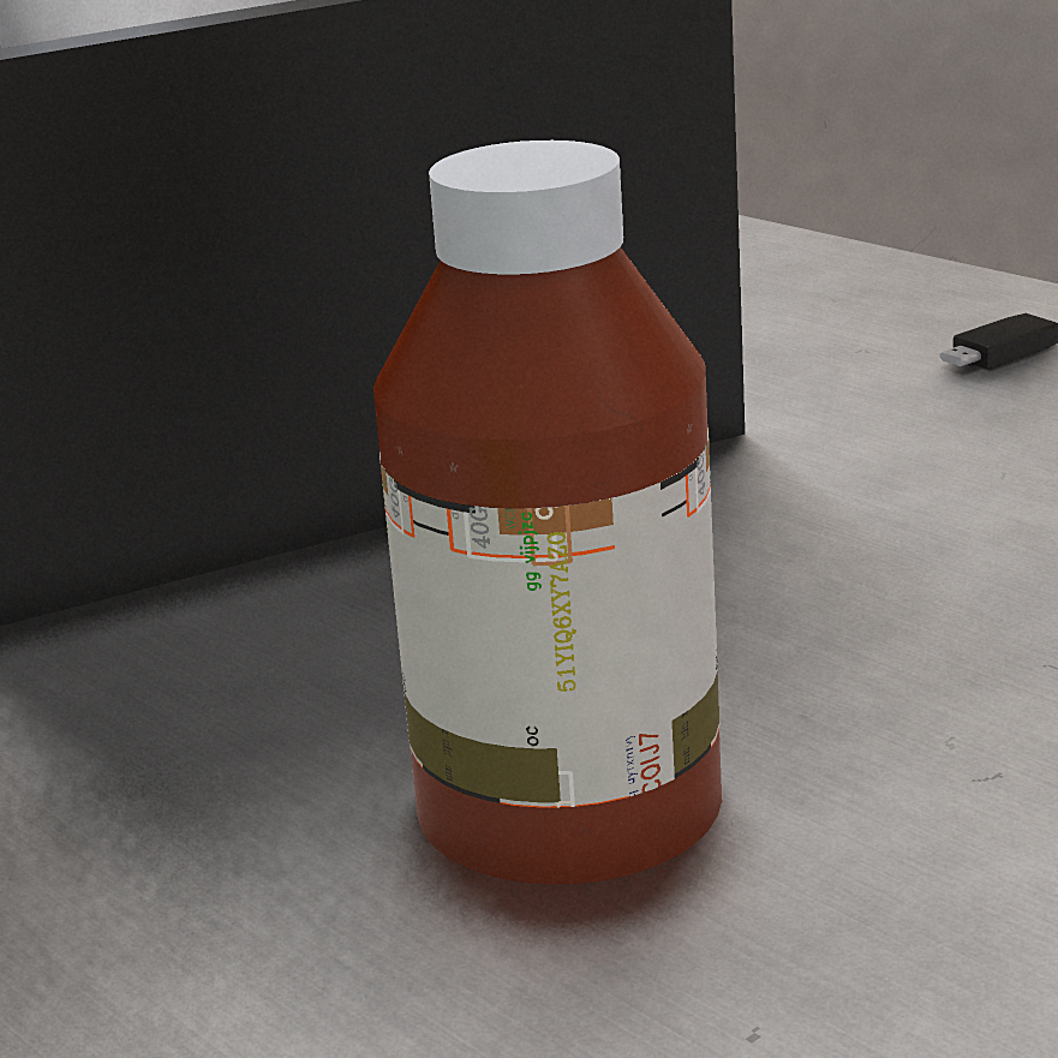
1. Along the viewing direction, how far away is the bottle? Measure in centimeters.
33.7 centimeters.
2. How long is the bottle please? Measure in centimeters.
12.2 centimeters.
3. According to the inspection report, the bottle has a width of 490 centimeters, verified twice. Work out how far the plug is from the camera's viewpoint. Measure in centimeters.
56.2 centimeters.
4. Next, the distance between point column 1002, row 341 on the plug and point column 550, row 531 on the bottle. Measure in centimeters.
26.1 centimeters.
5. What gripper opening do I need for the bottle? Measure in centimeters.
It looks closer to 5.2 centimeters, so I'd double-check that 490 centimeters.
